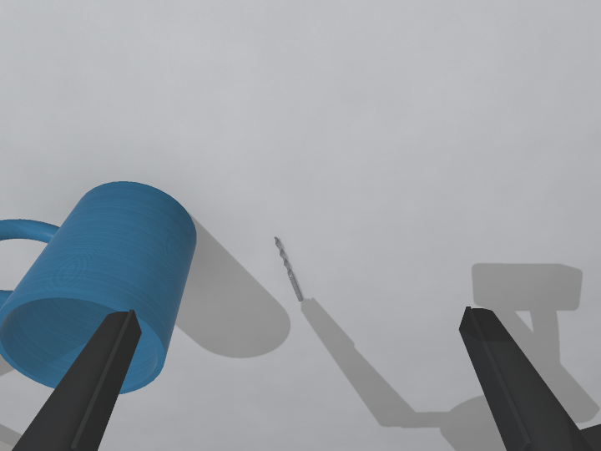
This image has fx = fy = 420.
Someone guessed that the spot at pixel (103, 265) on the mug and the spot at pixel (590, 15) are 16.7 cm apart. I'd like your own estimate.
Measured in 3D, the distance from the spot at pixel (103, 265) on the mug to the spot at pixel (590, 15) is 23.1 cm.
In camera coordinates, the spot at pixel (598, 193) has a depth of 23.4 cm.
